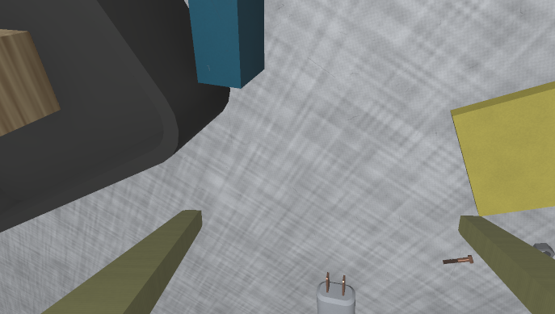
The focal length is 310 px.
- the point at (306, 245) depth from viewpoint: 248 millimetres
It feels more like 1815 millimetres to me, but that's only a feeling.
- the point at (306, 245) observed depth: 248 millimetres
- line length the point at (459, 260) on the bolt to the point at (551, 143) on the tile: 97 millimetres
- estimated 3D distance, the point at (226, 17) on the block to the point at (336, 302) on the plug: 217 millimetres
